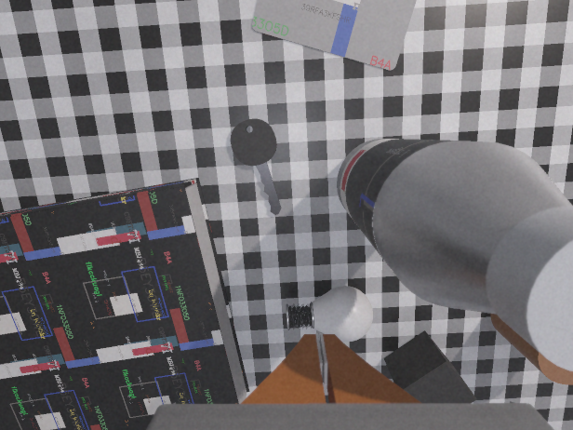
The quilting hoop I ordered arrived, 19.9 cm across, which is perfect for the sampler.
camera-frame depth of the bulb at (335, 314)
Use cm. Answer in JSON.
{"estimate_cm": 19.9}
